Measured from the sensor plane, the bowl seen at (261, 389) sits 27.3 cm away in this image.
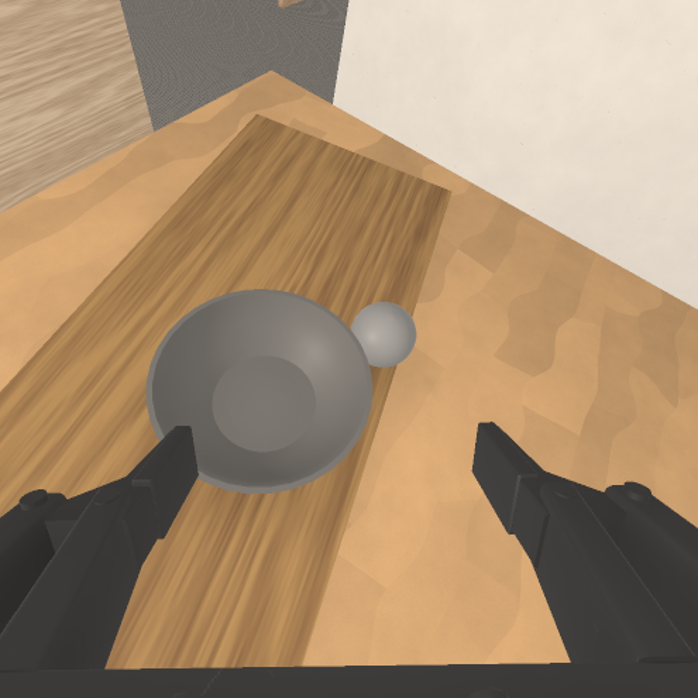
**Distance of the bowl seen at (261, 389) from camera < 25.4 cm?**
No

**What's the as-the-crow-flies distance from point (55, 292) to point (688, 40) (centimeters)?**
70.8

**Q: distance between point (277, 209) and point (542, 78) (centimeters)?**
44.2

